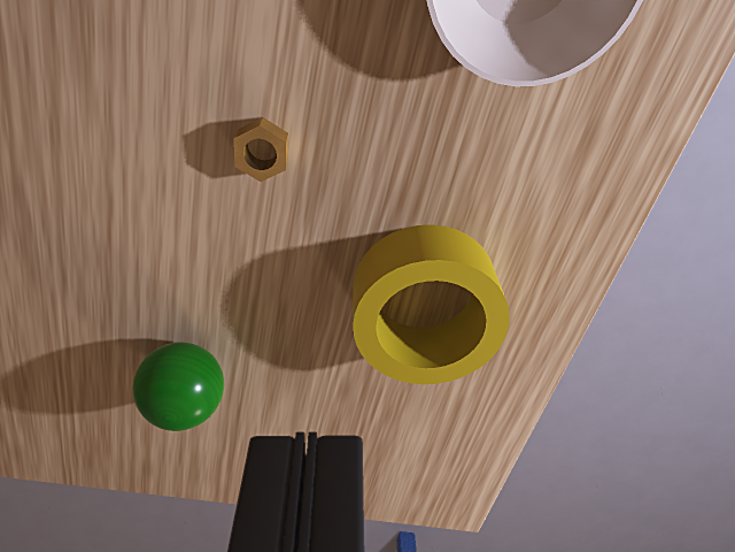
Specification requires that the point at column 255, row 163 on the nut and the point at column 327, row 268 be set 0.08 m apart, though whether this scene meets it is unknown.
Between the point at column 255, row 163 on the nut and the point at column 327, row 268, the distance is 0.1 m.
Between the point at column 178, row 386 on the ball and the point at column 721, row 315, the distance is 1.3 m.
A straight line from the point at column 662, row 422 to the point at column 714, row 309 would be 0.36 m long.
